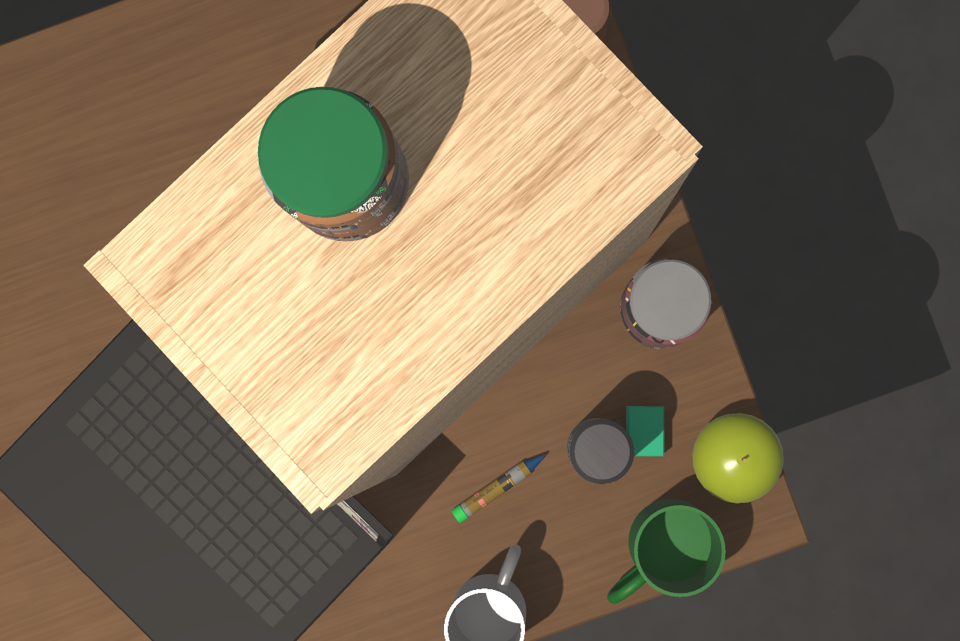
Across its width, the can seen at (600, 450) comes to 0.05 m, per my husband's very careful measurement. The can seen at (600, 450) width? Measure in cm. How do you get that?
True size = 5.0 cm (as stated)
No estimate is needed, so the answer is 5.0 cm.
